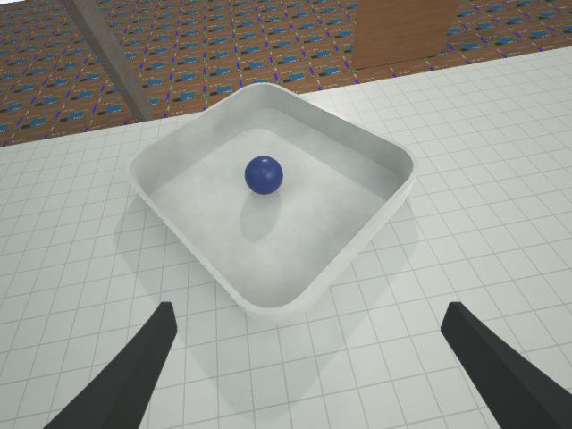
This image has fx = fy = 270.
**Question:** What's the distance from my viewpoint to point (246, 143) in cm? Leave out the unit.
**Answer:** 36.2

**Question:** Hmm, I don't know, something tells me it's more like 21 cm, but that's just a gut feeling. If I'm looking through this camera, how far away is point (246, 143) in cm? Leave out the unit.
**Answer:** 36.2

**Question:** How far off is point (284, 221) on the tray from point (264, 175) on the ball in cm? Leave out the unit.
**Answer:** 5.3

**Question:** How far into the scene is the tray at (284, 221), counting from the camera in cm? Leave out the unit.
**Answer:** 28.7

